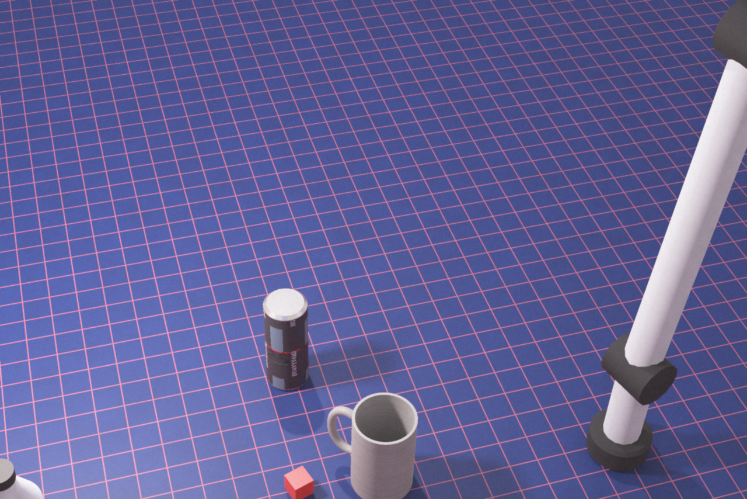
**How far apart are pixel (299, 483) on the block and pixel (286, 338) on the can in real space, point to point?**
It comes to 0.17 metres.

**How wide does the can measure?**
About 0.05 metres.

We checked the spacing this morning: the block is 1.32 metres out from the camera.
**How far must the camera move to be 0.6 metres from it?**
That comes to 0.72 metres.

